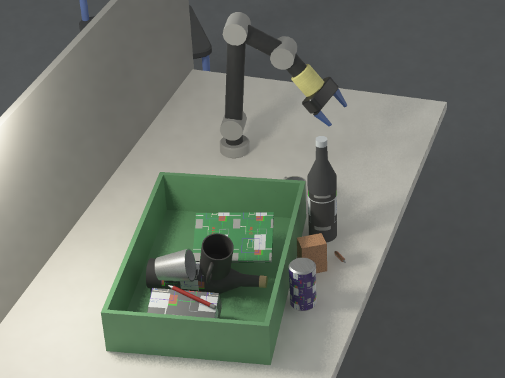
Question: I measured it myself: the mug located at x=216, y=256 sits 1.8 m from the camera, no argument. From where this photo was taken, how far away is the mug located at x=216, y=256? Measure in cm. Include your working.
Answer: Depth = 180.0 cm (your figure)
There's nothing to calculate: the depth is 180.0 cm.
